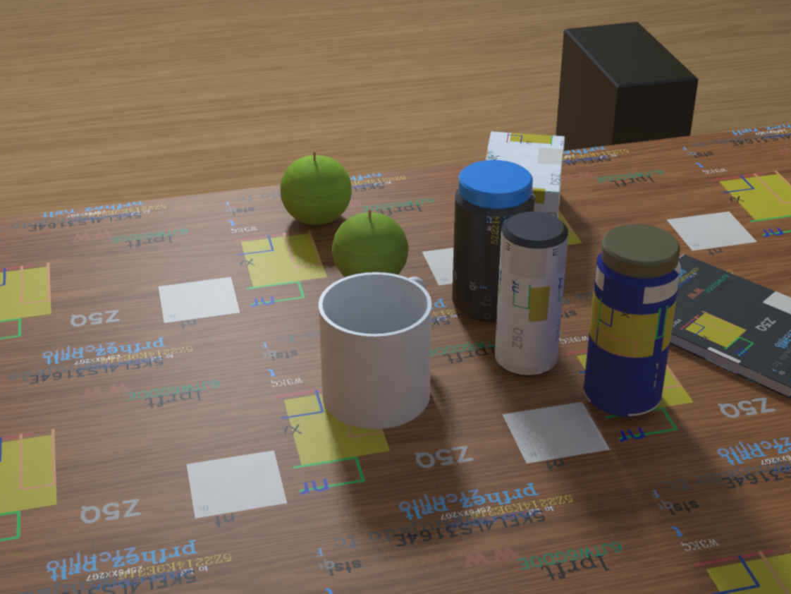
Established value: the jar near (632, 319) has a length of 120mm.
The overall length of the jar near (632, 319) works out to 120mm.
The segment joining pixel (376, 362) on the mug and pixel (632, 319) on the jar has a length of 152mm.
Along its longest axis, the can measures 108mm.
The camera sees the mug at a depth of 748mm.
